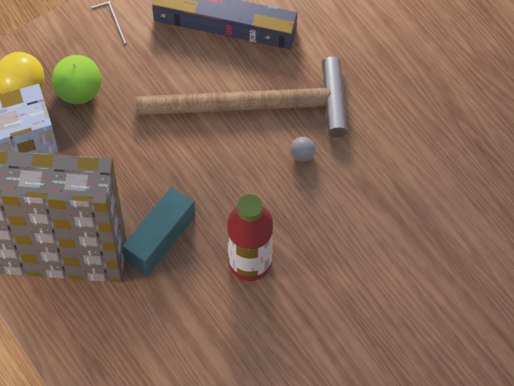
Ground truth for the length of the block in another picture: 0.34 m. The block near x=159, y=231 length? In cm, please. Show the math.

Distance from the camera ≈ 191.3 cm
Edges: (131, 265), (186, 197)
Size in pixels = √((186 − 131)² + (265 − 197)²) = 87 px
Focal length ≈ 1500 px
Actual size = distance from the camera × size in pixels ÷ focal length = 191.3 × 87 ÷ 1500 = 11.1 cm
